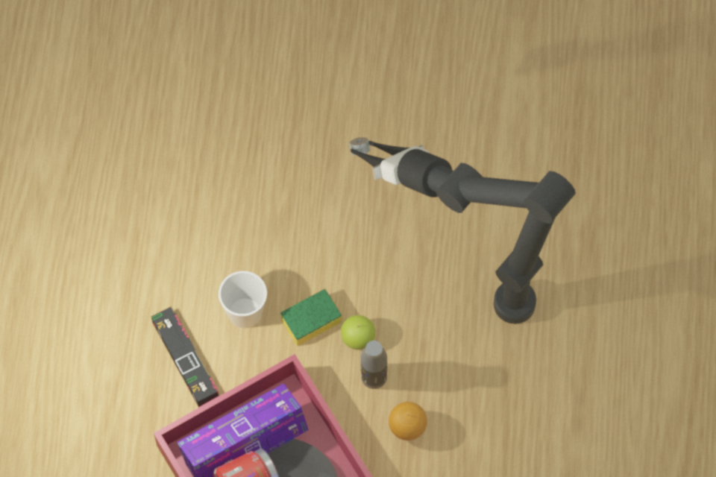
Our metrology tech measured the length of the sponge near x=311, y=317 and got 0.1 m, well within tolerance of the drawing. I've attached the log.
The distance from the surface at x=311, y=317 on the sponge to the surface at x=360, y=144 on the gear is 0.33 m.
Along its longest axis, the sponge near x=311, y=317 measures 0.1 m.
